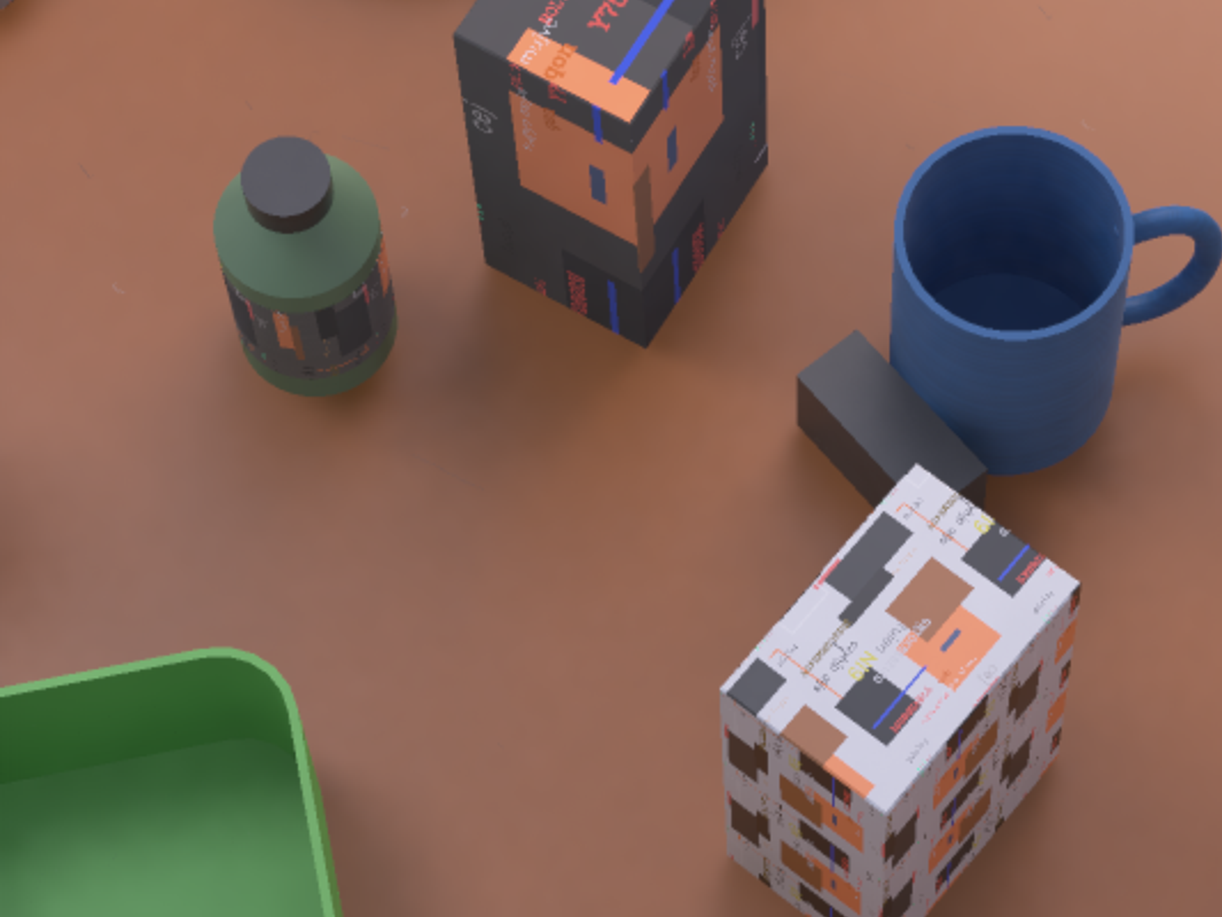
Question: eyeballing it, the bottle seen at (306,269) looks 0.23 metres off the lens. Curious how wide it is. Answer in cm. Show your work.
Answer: Depth ≈ 158.4 cm
Edges: (225, 285), (383, 246)
Apparent span = √((383 − 225)² + (285 − 246)²) = 163 px
Focal length ≈ 4680 px
Real span = depth × apparent span ÷ focal length = 158.4 × 163 ÷ 4680 = 5.5 cm
